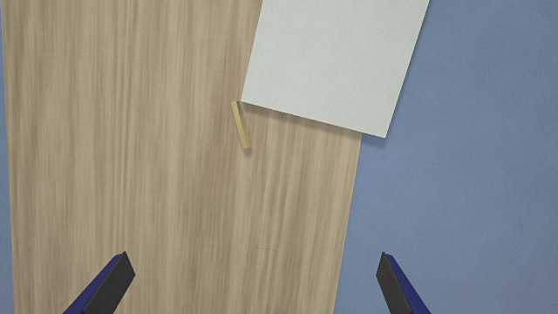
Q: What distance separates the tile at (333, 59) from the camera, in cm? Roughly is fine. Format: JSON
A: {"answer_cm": 15}
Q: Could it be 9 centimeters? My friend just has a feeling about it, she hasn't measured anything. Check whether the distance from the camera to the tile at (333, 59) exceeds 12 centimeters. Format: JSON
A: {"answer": true}
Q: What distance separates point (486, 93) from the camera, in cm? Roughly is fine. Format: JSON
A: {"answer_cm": 15}
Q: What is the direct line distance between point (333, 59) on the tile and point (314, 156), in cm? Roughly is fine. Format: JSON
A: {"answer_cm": 6}
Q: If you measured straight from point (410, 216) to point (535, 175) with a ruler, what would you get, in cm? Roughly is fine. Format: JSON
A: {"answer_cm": 8}
